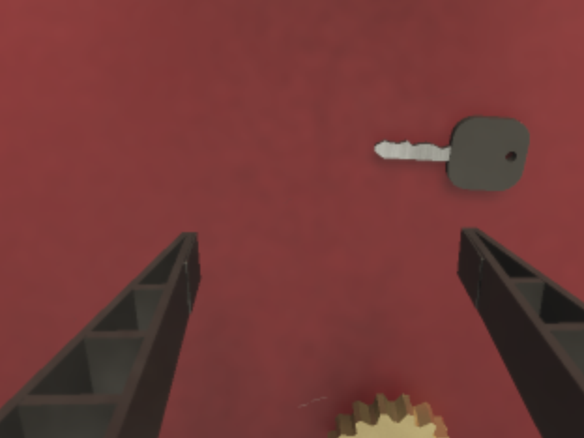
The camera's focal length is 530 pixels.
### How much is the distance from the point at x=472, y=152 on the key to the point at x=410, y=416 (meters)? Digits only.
0.115

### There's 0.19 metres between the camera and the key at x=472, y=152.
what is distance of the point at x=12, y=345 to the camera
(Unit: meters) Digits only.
0.234

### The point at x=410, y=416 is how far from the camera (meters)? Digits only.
0.237

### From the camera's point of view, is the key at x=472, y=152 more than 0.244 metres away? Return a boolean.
false

